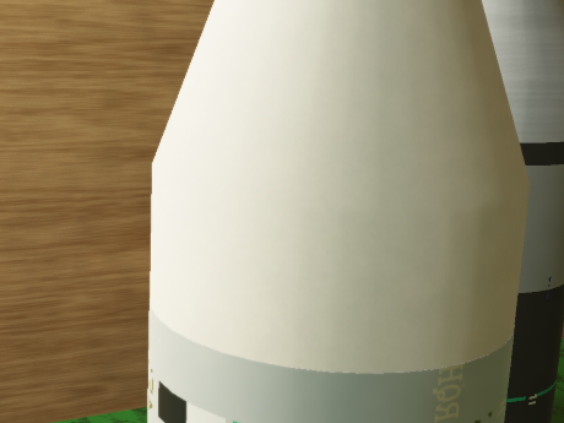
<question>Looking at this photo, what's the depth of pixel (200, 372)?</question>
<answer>131 millimeters.</answer>
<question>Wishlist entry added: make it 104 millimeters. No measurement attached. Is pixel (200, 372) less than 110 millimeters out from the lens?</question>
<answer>No.</answer>
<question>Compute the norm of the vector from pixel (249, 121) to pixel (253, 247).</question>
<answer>17 millimeters.</answer>
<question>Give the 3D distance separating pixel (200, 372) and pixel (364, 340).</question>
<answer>25 millimeters.</answer>
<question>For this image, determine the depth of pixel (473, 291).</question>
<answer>128 millimeters.</answer>
